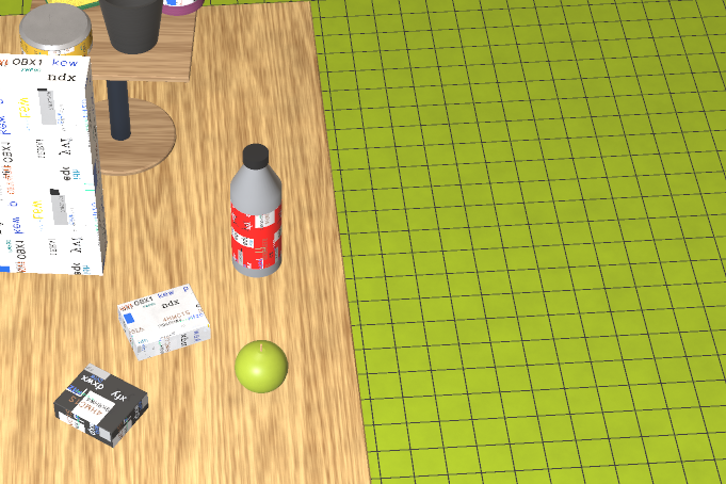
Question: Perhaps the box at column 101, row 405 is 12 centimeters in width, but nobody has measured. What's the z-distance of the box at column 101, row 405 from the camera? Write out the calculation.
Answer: True span ≈ 8.7 cm
Endpoints: (68, 387), (134, 422)
Span in the image = √((134 - 68)² + (422 - 387)²) = 75 px
Focal length ≈ 1960 px
Distance from the camera = focal length × true span / span in the image = 1960 × 8.7 / 75 = 227.4 cm
